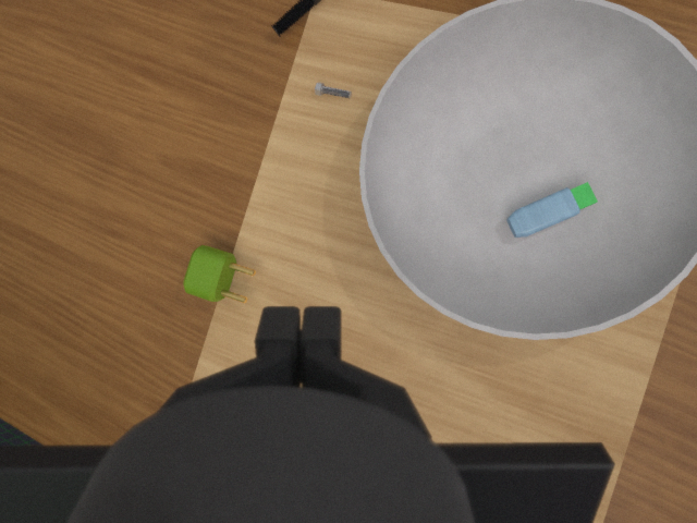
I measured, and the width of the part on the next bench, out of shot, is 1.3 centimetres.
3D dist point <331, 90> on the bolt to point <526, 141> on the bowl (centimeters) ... 13.1
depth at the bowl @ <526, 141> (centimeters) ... 29.6
